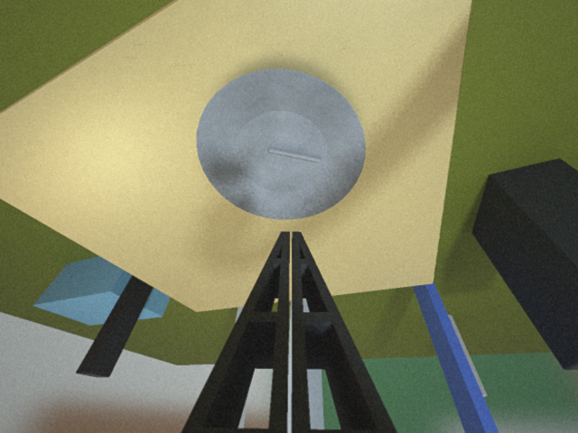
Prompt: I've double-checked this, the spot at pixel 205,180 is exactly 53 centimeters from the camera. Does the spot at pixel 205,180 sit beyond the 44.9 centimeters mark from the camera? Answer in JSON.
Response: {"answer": true}

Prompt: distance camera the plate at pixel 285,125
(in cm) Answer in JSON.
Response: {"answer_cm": 42}

